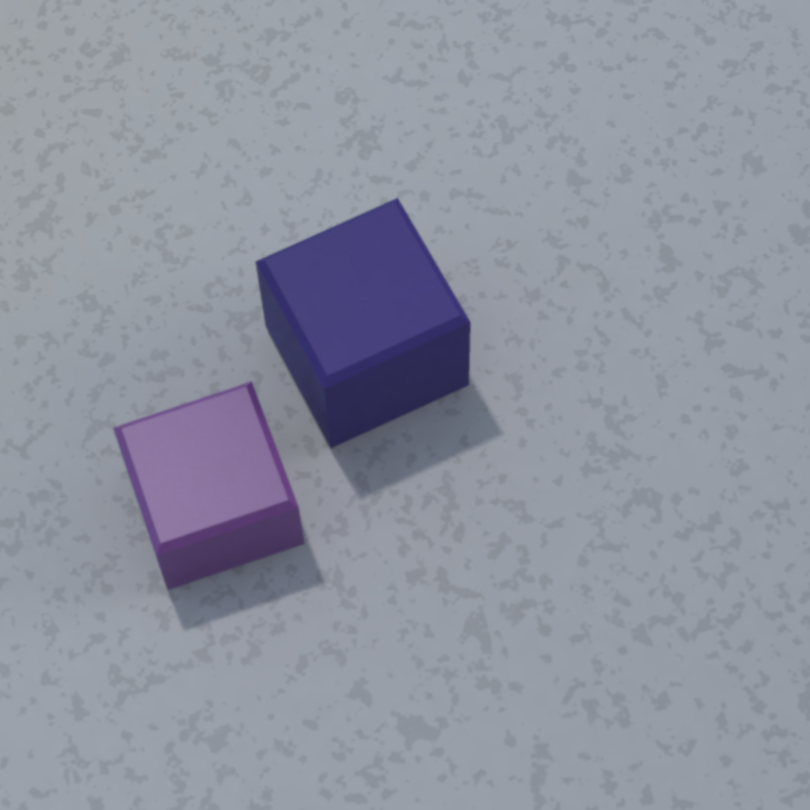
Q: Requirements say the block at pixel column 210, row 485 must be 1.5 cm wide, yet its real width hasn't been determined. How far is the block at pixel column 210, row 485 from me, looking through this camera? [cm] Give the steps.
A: Actual size ≈ 2.1 cm
Edge pixels: (139, 509), (281, 461)
Apparent size = √((281 − 139)² + (509 − 461)²) = 150 px
Focal length ≈ 2200 px
Depth = focal length × actual size / apparent size = 2200 × 2.1 / 150 = 30.8 cm
